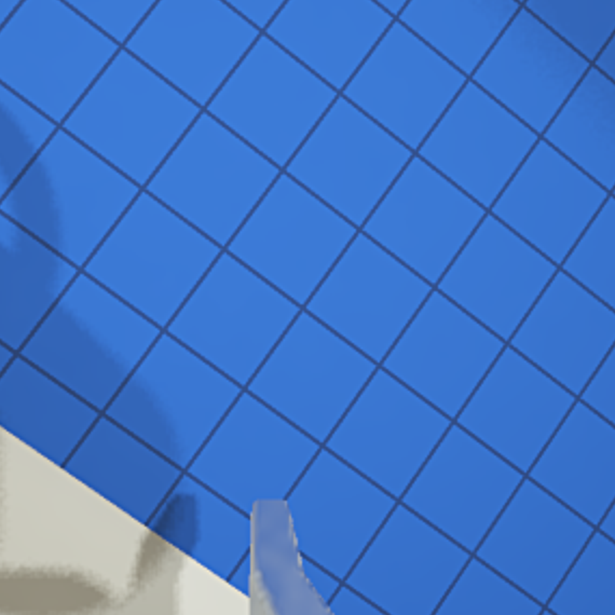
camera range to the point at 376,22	25.5 cm
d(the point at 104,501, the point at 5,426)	3.7 cm
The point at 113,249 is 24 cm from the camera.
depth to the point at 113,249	24 cm
